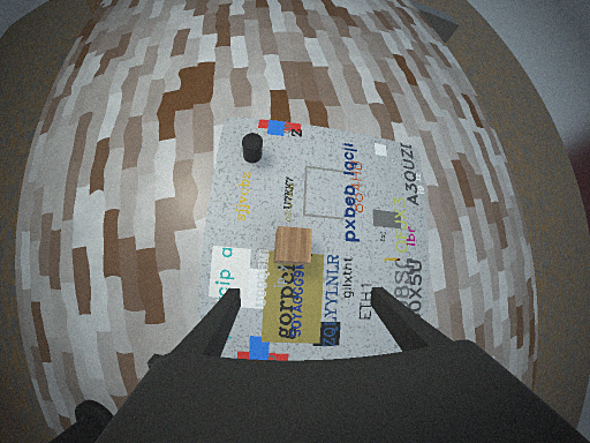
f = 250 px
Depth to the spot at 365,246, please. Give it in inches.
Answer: 14.9 inches
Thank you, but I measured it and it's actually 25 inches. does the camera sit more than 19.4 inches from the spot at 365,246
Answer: Yes
